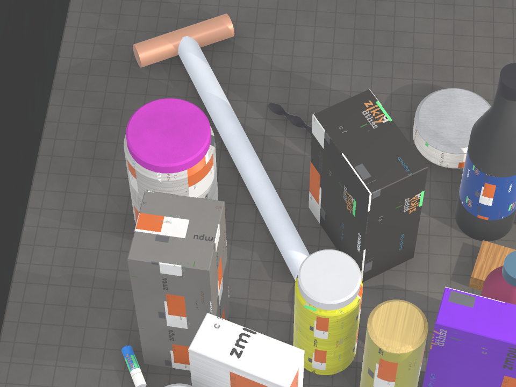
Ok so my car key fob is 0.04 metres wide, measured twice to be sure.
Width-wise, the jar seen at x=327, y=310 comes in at 0.06 metres.
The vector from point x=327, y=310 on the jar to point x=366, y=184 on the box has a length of 0.12 metres.
